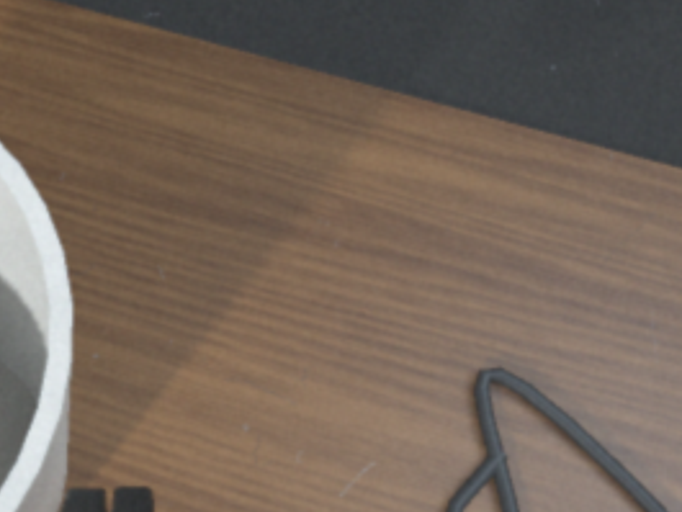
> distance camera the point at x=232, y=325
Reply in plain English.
The depth of the point at x=232, y=325 is 243 millimeters.
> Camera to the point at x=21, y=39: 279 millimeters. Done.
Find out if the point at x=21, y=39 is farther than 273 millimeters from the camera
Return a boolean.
True
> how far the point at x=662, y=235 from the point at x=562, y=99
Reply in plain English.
As the crow flies, the point at x=662, y=235 to the point at x=562, y=99 is 45 millimeters.
